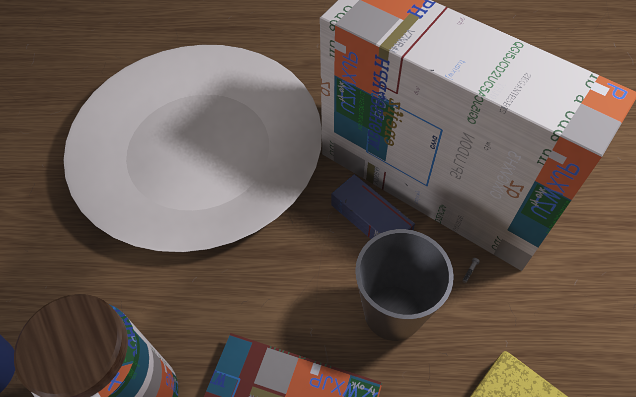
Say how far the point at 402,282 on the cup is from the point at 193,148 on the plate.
0.233 meters
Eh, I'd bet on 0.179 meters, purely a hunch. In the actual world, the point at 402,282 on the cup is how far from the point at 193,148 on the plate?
0.233 meters
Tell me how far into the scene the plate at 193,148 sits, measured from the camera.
0.543 meters
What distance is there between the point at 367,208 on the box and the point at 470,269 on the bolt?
0.098 meters
